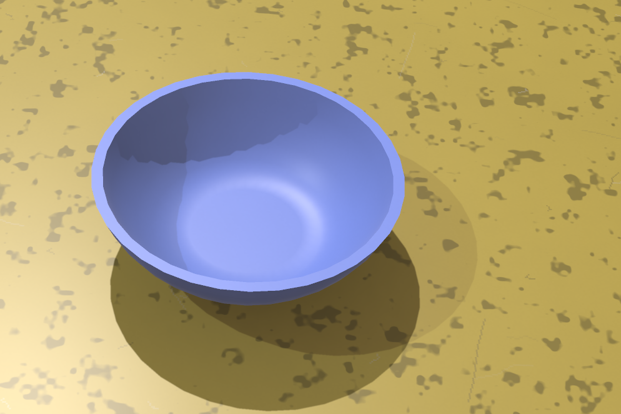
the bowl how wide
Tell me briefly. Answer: The span of the bowl from edge to edge is 3.2 inches.
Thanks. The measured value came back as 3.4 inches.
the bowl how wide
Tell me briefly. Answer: The span of the bowl from edge to edge is 3.4 inches.
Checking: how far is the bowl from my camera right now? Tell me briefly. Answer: The camera sees the bowl at a depth of 14.6 inches.
